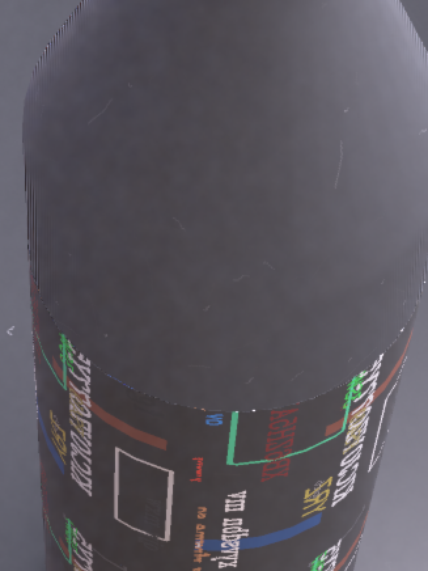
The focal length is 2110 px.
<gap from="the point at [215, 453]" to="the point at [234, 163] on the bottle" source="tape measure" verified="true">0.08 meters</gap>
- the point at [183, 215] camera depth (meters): 0.341
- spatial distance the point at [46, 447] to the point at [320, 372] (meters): 0.091
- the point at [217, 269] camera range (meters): 0.345
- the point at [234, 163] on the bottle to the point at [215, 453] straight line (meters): 0.08
